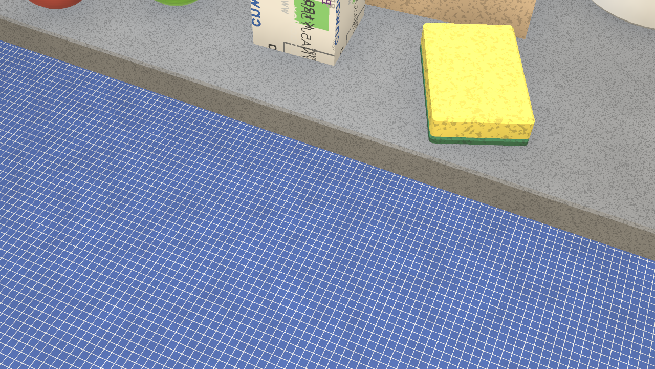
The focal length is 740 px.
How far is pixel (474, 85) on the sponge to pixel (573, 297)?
1070 mm
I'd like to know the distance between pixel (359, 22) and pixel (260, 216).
1019 mm
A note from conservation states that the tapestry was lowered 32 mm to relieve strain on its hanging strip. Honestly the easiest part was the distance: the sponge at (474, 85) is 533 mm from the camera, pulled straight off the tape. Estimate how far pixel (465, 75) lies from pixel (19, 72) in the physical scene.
1623 mm
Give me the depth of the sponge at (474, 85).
533 mm
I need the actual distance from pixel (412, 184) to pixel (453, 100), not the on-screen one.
1152 mm
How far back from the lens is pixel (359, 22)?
616 mm
